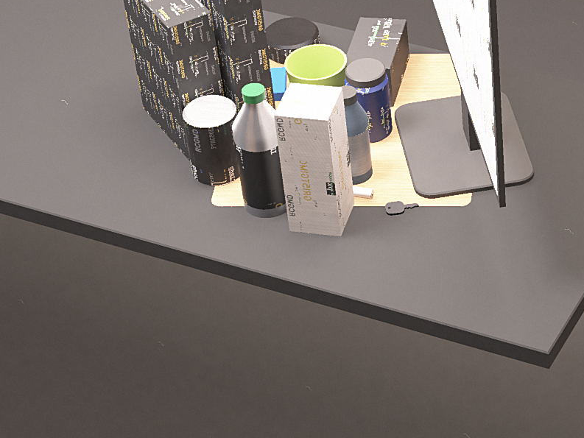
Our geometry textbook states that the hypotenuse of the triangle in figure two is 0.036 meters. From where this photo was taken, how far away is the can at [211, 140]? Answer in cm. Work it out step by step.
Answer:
Actual size ≈ 6.4 cm
Edges: (187, 141), (233, 139)
Size in the image = √((233 − 187)² + (141 − 139)²) = 46 px
Focal length ≈ 1980 px
Distance from the camera = focal length × actual size ÷ size in the image = 1980 × 6.4 ÷ 46 = 275.5 cm
